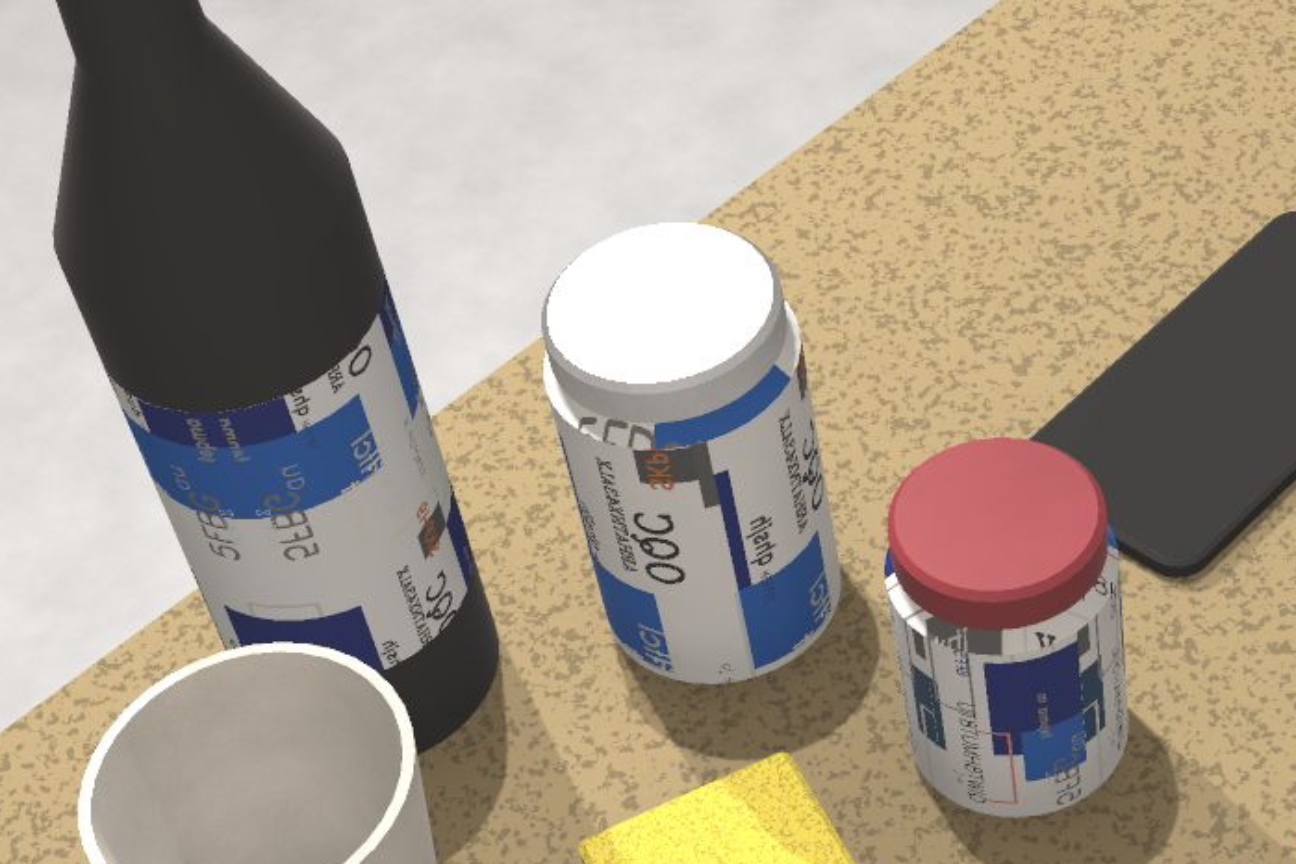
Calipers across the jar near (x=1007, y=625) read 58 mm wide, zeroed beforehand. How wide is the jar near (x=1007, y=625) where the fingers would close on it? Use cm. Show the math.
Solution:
Real span = 5.8 cm, as given
So the width is 5.8 cm.
